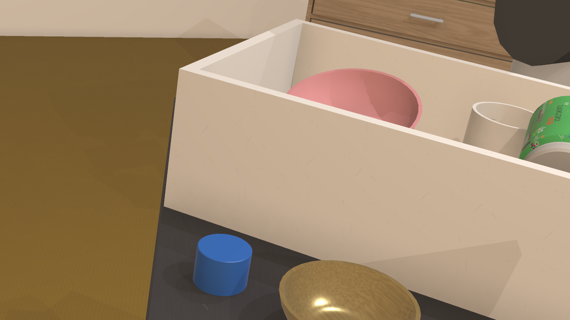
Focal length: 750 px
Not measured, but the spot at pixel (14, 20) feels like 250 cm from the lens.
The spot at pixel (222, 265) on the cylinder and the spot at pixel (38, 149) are 202 cm apart.
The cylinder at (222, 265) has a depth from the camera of 51 cm.
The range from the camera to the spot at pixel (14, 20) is 341.1 cm.
